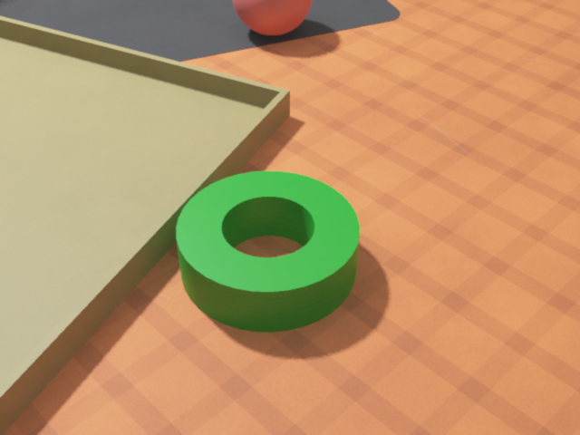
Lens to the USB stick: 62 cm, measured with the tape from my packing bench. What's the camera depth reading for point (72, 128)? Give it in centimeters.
About 33 cm.
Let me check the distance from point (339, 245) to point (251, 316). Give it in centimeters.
About 3.8 cm.
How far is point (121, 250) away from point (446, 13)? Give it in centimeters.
About 25.3 cm.
